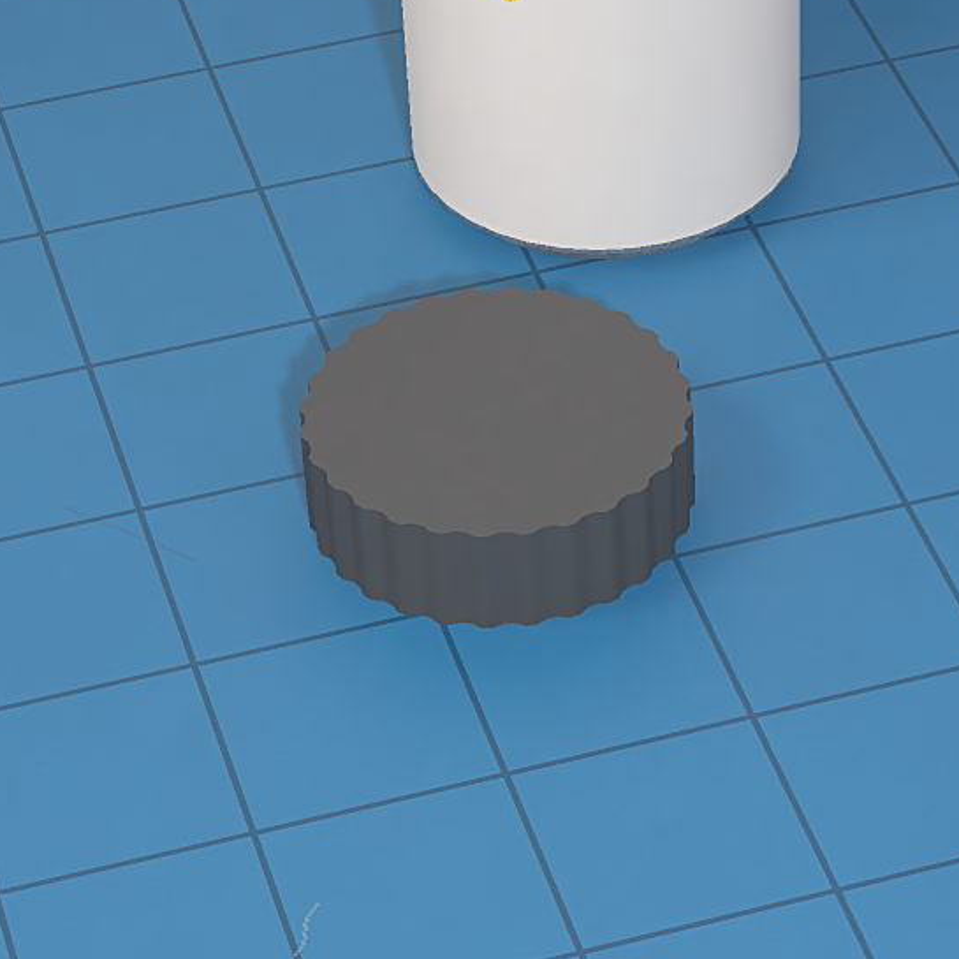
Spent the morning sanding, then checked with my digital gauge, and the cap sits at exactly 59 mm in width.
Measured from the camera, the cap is 671 mm away.
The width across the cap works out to 59 mm.
